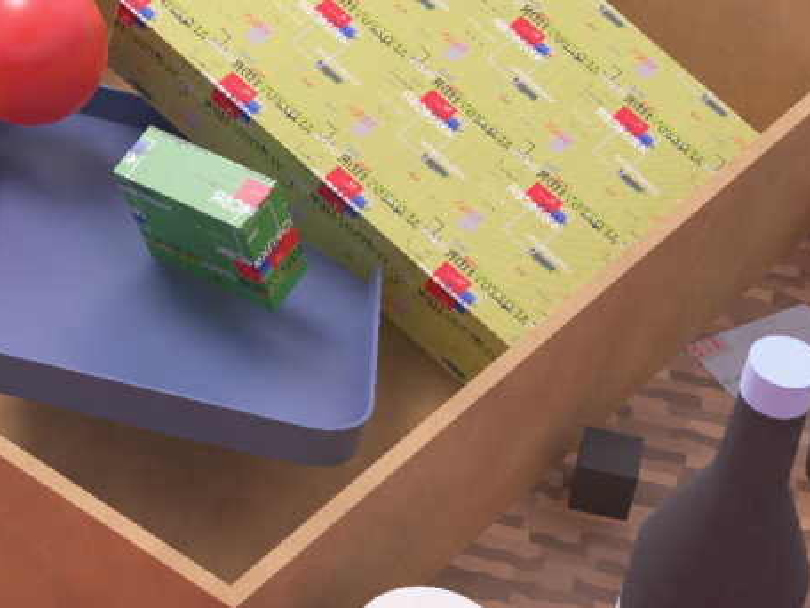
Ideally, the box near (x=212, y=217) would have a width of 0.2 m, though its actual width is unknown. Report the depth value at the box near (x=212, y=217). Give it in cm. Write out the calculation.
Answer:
True span: about 10.4 cm
Edges: (114, 173), (307, 261)
Span in pixels = sqrt((307 - 114)^2 + (261 - 173)^2) = 212 px
Focal length: about 3080 px
Distance = focal length * true span / span in pixels = 3080 * 10.4 / 212 = 151.1 cm
